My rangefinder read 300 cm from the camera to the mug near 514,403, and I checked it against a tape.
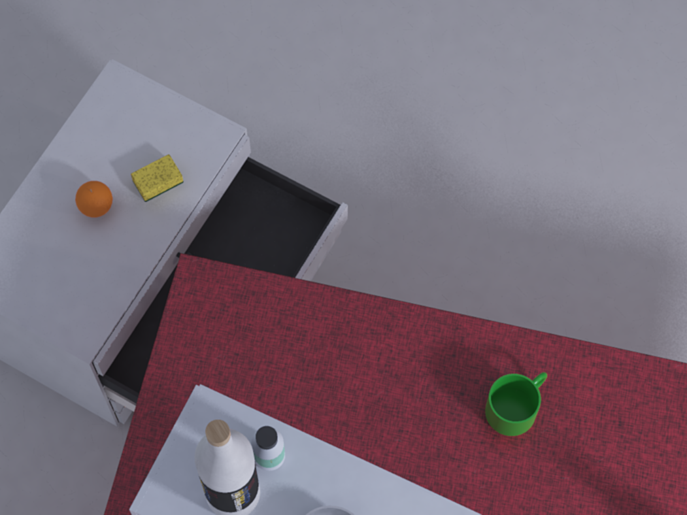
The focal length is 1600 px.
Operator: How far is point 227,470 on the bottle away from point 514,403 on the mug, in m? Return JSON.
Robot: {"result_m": 0.94}
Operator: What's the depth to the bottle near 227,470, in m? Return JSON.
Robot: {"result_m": 2.19}
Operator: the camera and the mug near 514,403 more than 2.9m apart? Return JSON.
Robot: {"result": true}
